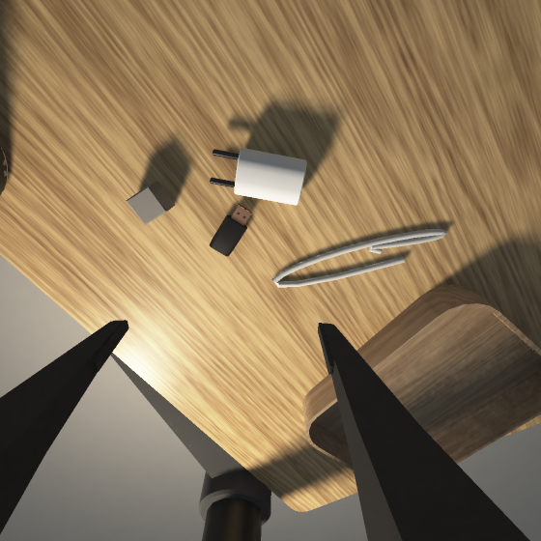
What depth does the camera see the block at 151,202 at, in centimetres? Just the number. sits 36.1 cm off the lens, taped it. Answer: 36.1
